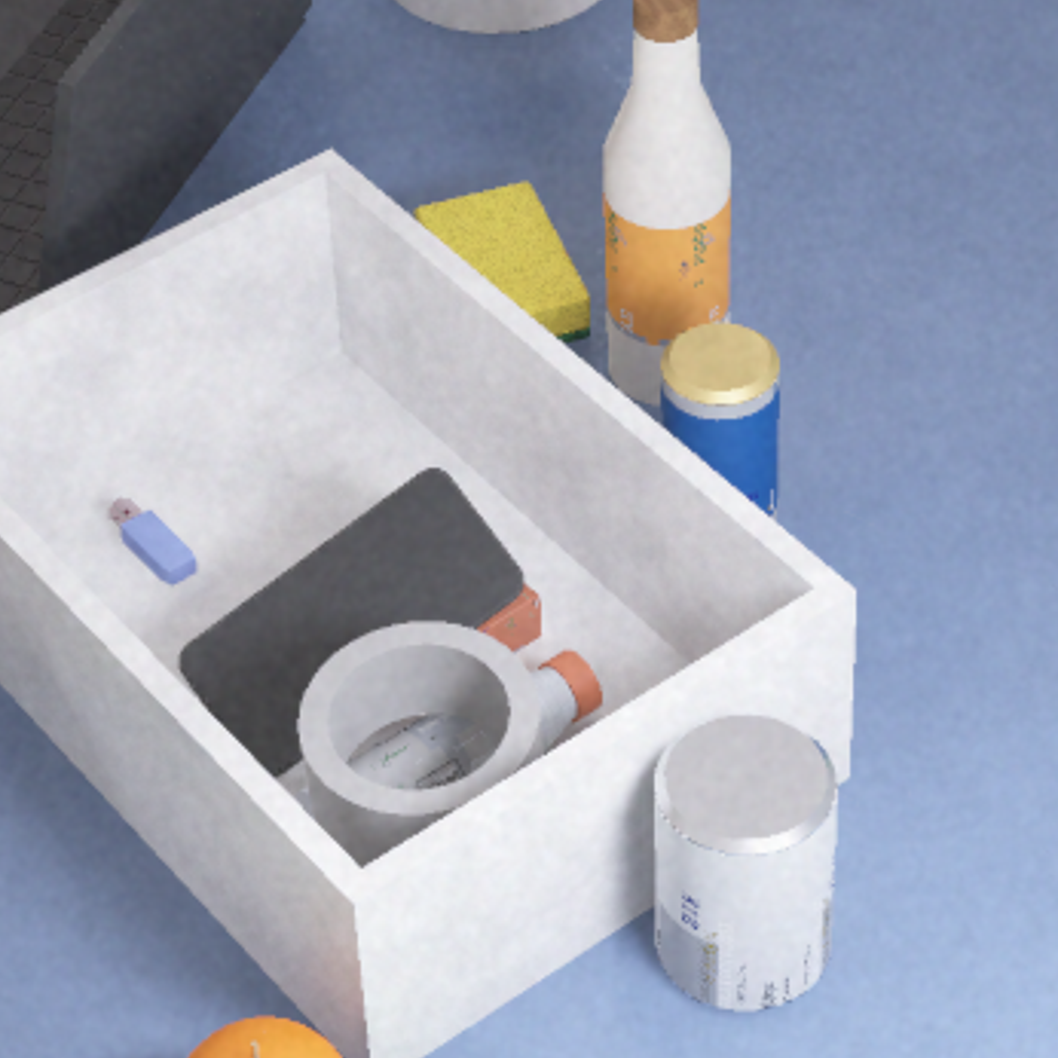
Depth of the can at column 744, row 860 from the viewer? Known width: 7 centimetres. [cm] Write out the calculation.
Actual size = 7.0 cm (from the question)
Endpoints: (655, 862), (833, 862)
Size in pixels = 833 - 655 = 178 px
Focal length ≈ 3610 px
Depth = focal length × actual size / size in pixels = 3610 × 7.0 / 178 = 142.0 cm
